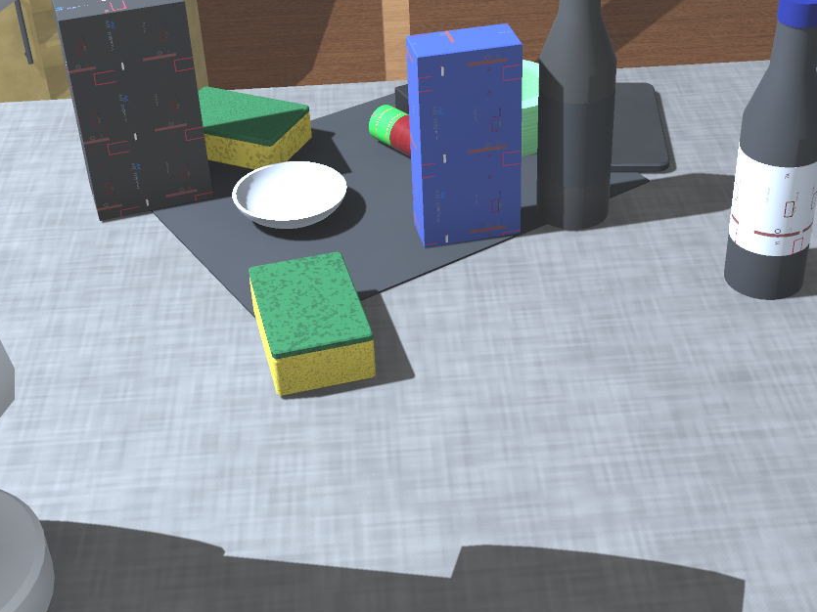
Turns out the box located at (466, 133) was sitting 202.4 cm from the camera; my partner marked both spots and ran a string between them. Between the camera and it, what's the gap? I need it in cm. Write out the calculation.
Depth ≈ 202.4 cm (your figure)
So the depth is 202.4 cm.
